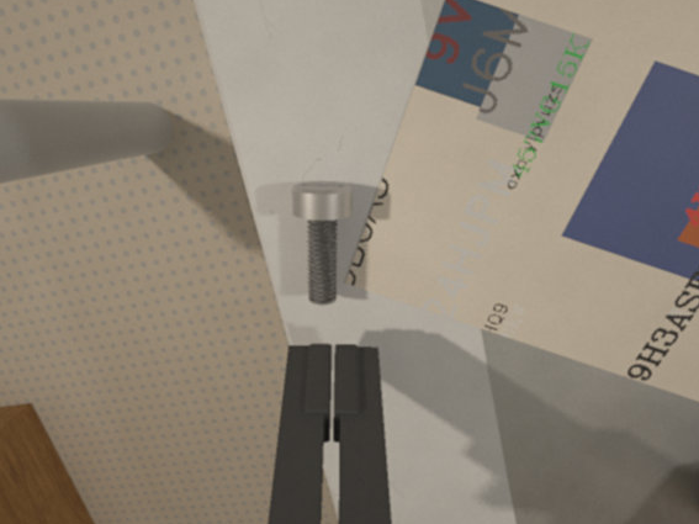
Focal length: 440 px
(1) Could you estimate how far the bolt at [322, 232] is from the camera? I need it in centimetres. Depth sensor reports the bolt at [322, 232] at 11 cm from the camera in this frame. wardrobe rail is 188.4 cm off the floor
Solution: The stated value is 11 cm.
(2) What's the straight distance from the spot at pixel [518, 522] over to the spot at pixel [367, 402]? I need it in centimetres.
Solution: It comes to 9.3 cm.
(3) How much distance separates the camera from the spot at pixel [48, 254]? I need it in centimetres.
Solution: 72.6 cm from the camera.
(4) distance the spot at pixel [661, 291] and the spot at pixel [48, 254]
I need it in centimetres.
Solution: 85.1 cm
